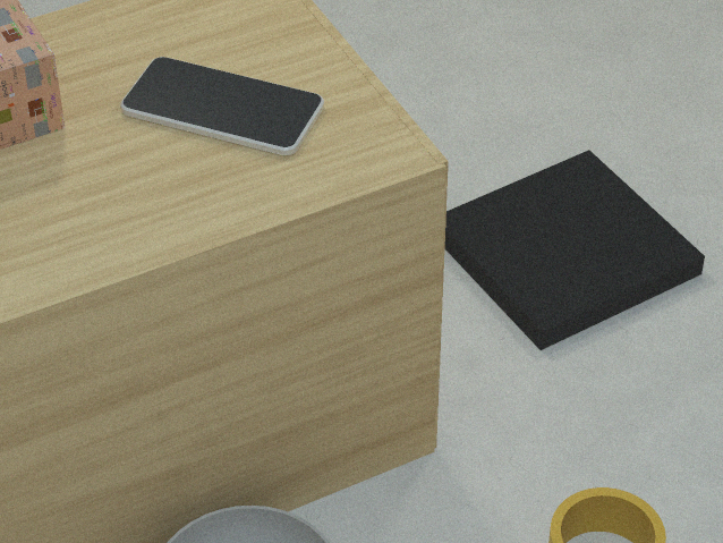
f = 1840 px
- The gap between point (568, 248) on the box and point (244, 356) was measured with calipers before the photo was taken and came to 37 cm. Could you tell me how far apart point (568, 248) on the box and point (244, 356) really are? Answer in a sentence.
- Taking depth into account, point (568, 248) on the box and point (244, 356) are 37 cm apart.
